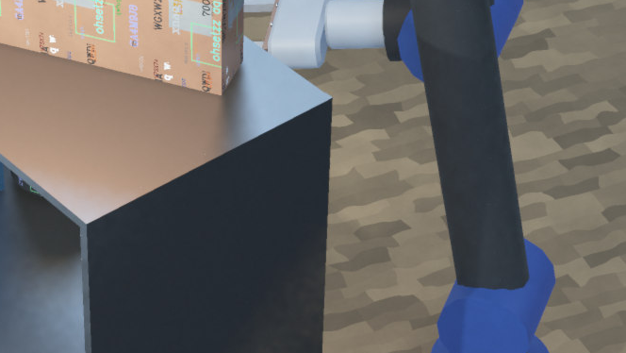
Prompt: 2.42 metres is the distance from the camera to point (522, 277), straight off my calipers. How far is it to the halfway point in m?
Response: 1.21 metres.

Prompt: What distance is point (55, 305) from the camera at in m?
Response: 2.22 metres.

